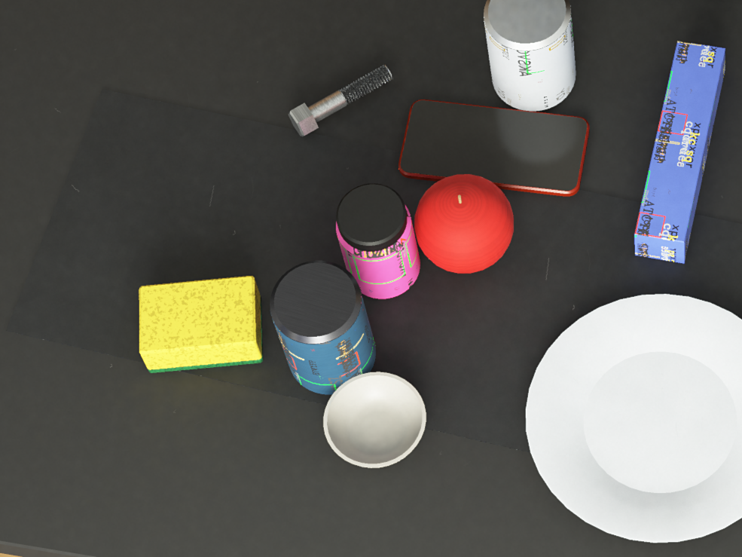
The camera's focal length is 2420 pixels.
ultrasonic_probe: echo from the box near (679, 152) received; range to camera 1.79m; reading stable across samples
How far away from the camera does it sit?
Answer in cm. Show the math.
Distance = 179.0 cm (your figure)
There's nothing to calculate: the depth is 179.0 cm.
